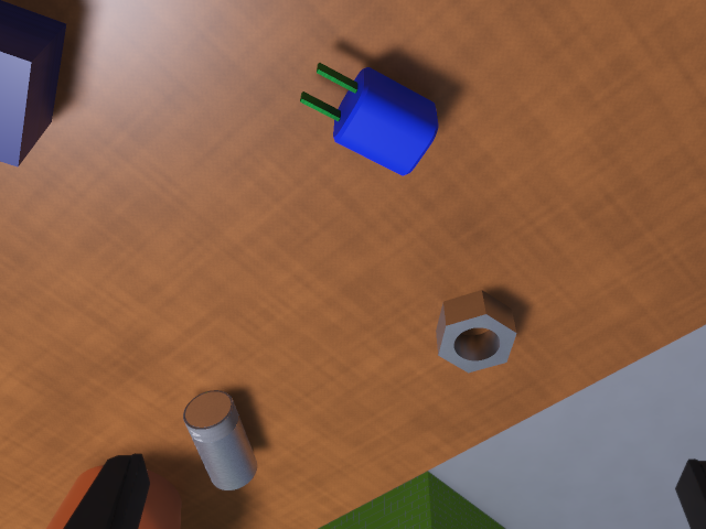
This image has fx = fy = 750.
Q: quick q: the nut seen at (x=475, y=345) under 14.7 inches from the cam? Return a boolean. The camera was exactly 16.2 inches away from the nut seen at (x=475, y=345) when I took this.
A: false
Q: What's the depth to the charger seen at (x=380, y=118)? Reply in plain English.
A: The scene depth at the charger seen at (x=380, y=118) is 11.9 inches.
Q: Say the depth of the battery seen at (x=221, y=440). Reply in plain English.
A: Measured from the camera, the battery seen at (x=221, y=440) is 17.1 inches away.
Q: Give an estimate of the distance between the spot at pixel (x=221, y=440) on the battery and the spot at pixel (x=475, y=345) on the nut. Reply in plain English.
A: The vector from the spot at pixel (x=221, y=440) on the battery to the spot at pixel (x=475, y=345) on the nut has a length of 6.2 inches.
